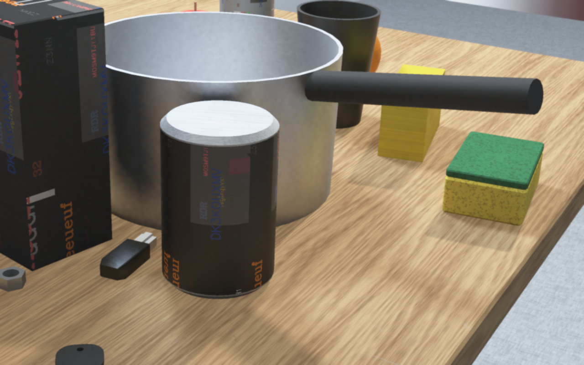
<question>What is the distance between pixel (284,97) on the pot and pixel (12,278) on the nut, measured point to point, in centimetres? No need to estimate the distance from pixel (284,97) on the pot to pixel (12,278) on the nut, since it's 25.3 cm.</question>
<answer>25.3 cm</answer>
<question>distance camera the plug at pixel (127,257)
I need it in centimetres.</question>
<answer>roughly 74.4 cm</answer>
